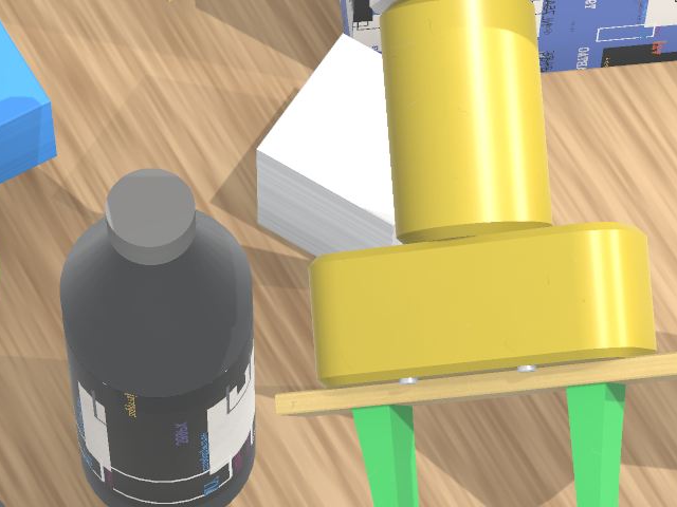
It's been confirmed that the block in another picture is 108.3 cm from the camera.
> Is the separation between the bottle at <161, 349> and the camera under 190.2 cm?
Yes
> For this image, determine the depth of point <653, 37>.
140.7 cm
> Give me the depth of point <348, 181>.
132.9 cm
